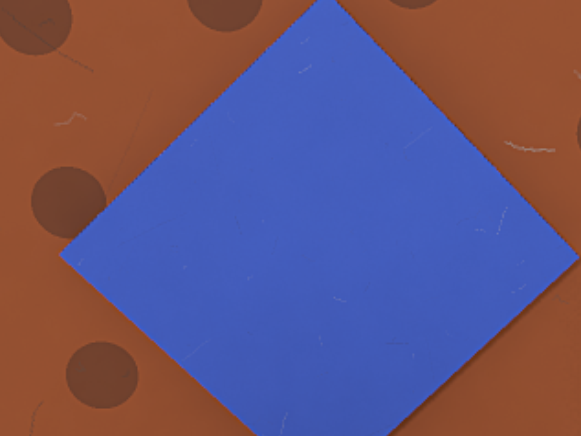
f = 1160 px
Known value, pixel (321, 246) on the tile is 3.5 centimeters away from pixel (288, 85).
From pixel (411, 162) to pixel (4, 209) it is 8.7 centimeters.
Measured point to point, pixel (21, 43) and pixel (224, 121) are 4.5 centimeters apart.
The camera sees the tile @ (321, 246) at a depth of 24.9 centimeters.
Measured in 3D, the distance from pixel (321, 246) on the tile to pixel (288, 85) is 3.5 centimeters.
